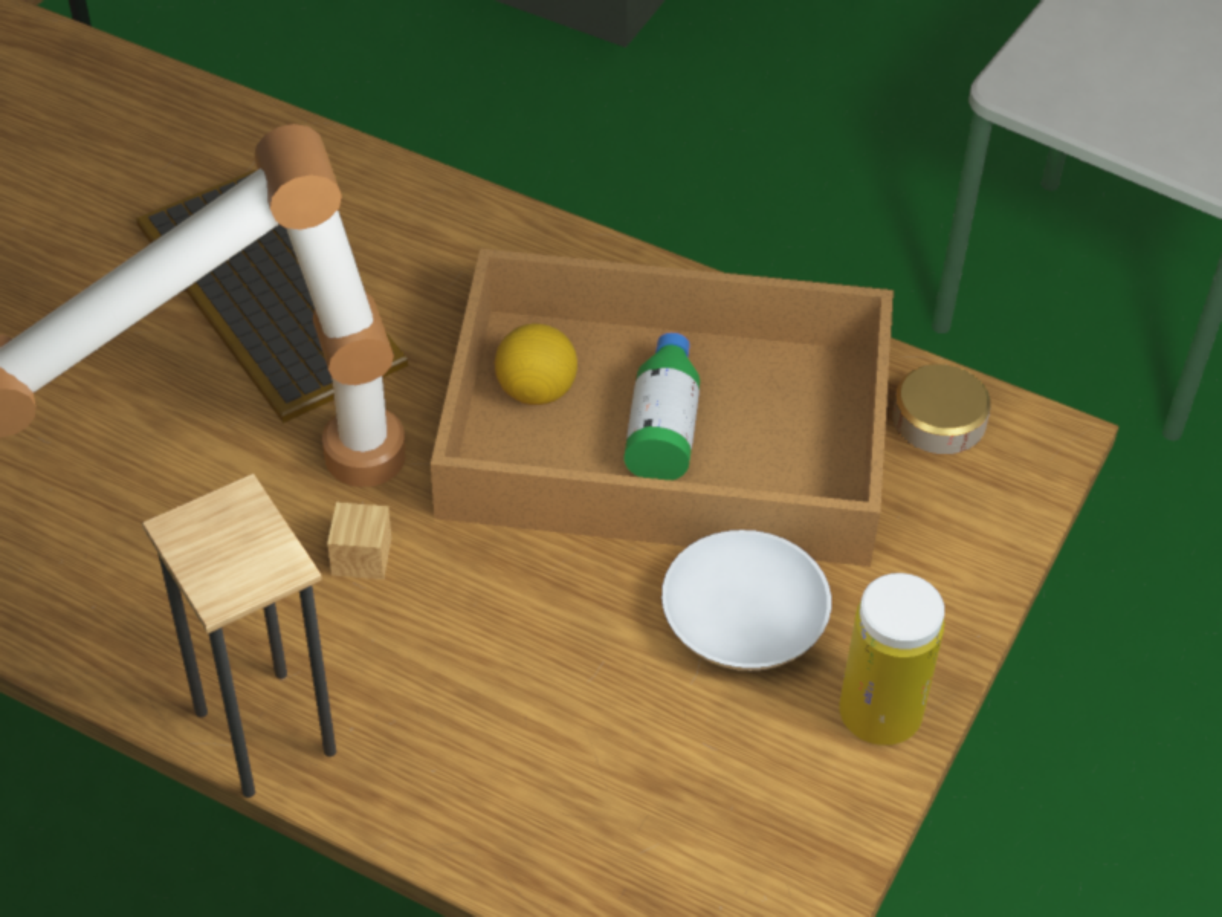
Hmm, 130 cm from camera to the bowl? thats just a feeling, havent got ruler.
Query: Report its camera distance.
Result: 183 cm
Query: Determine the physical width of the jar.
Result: 7 cm
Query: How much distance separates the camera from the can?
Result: 193 cm
